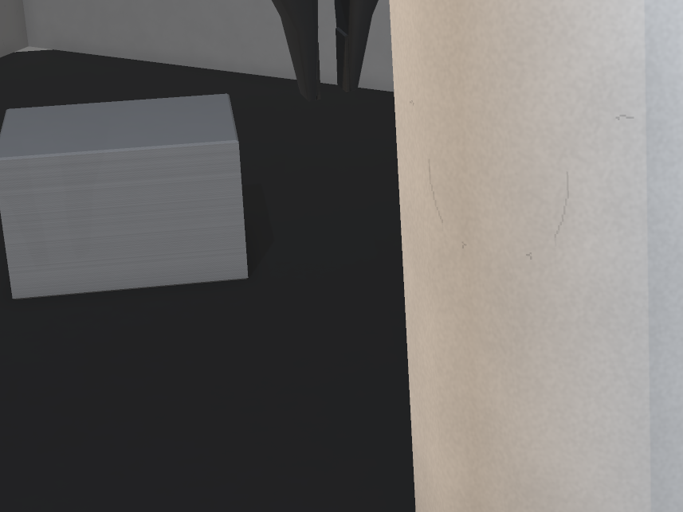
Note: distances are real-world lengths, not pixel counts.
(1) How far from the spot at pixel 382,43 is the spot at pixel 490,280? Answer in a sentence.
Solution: They're about 387.4 cm apart.
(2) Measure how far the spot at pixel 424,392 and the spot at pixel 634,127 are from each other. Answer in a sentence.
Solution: It comes to 6 cm.
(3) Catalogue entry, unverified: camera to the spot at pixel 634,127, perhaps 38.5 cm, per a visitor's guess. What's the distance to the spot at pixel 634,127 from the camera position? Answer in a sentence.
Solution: Its depth is about 19.3 cm.
